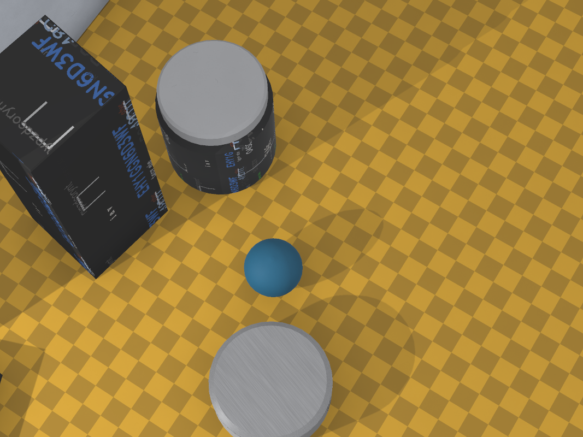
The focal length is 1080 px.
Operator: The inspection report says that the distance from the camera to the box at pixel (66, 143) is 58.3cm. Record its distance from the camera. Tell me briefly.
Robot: The depth is 58.3cm.
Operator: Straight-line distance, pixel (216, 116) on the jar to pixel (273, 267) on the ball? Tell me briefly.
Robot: Straight line: 10.6cm.
